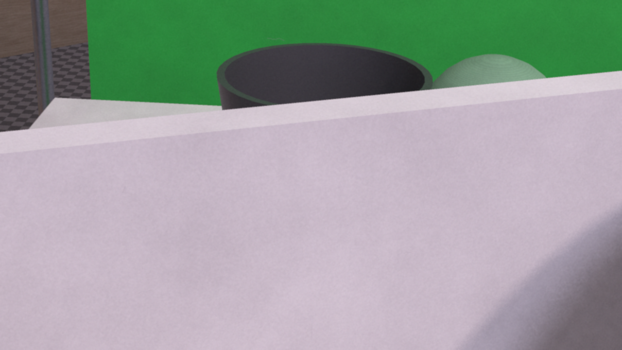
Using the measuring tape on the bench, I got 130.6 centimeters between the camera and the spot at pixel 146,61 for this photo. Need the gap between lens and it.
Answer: 130.6 centimeters
